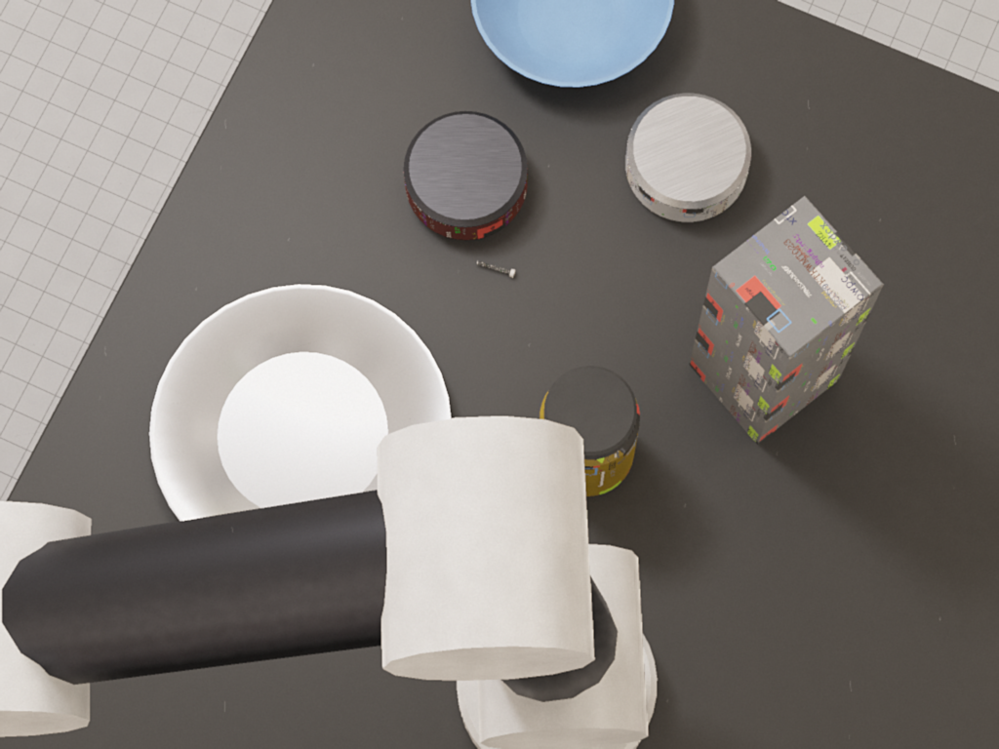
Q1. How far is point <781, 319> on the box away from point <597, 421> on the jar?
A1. 0.15 metres

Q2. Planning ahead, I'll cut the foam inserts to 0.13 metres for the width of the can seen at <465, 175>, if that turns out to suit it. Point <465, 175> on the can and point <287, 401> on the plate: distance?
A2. 0.2 metres

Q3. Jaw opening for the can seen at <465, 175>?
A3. 0.08 metres

